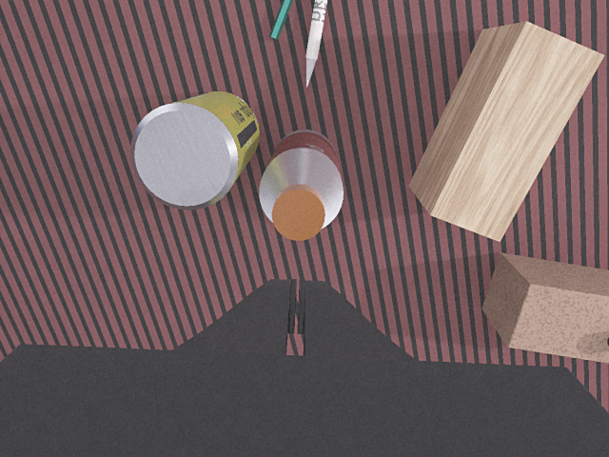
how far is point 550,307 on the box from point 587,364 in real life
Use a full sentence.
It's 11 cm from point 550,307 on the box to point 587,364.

The Euclidean distance from point 550,307 on the box to point 587,364 measures 11 cm.

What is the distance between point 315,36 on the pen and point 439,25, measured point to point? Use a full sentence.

Going straight from point 315,36 on the pen to point 439,25 covers 7.4 cm.

